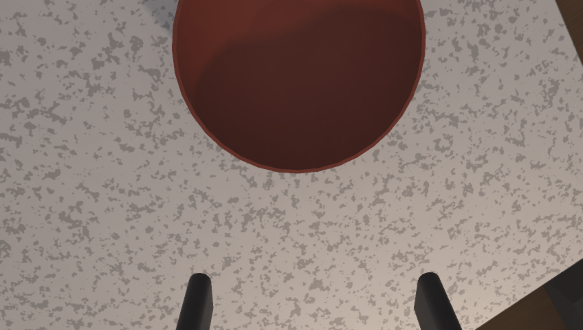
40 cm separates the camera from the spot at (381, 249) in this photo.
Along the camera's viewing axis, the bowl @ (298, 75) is 34 cm out.
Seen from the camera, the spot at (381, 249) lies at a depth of 40 cm.
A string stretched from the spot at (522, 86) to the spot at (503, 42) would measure 3.9 cm.
